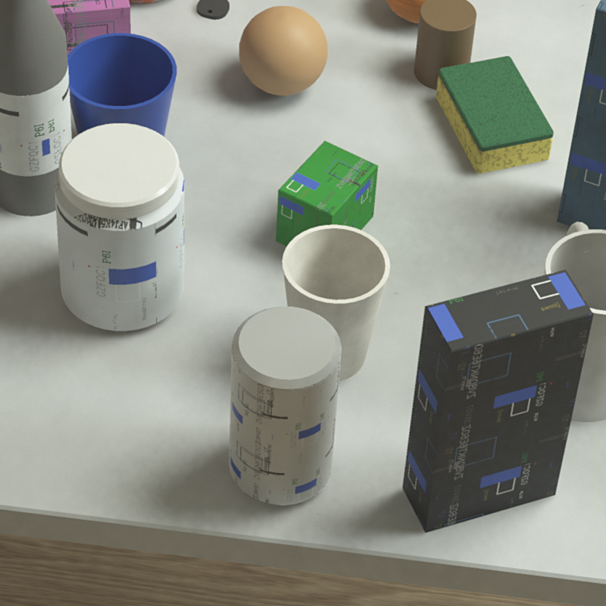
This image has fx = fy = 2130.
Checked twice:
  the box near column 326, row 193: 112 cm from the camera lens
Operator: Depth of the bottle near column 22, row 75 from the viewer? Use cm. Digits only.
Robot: 108
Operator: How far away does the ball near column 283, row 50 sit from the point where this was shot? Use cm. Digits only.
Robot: 119
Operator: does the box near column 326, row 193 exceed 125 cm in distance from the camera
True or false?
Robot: false
